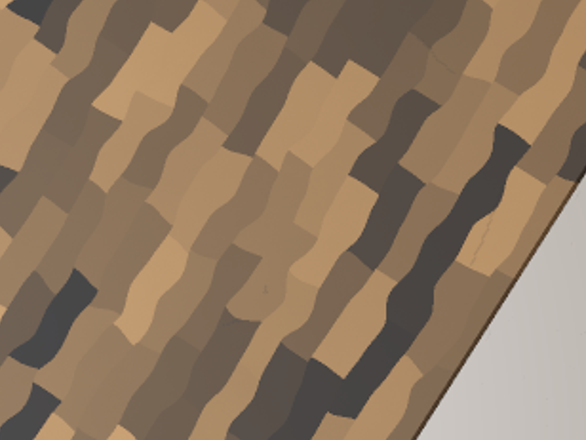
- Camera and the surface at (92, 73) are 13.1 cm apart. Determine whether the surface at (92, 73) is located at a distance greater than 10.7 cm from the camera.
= Yes.
